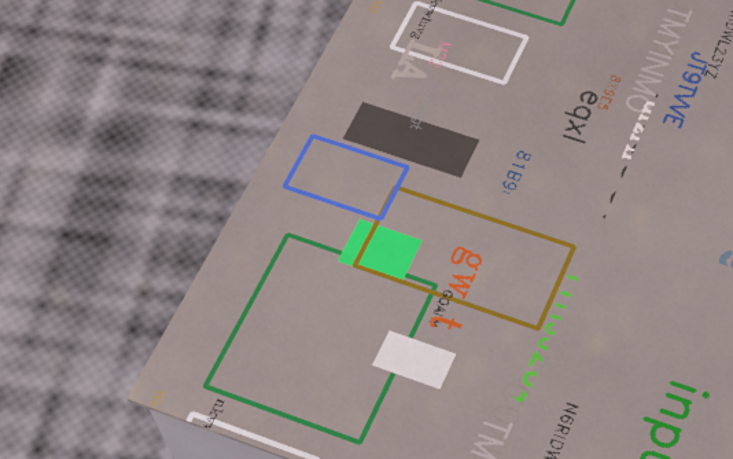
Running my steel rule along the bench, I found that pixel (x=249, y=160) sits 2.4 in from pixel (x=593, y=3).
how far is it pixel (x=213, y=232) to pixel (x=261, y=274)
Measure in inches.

1.5 in.

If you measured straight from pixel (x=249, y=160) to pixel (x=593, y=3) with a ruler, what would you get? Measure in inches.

2.4 in.

